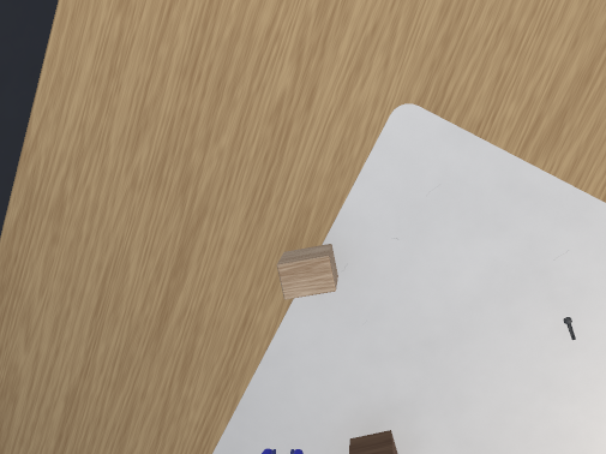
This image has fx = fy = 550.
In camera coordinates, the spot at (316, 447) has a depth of 449 millimetres.
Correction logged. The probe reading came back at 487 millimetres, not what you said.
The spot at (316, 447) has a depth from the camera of 487 millimetres.
